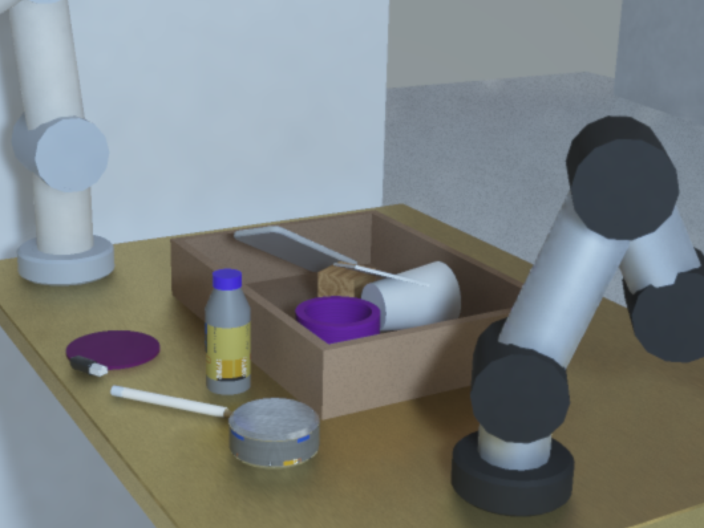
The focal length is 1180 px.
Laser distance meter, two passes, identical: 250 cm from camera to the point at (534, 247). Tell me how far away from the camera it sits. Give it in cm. The answer is 250 centimeters.
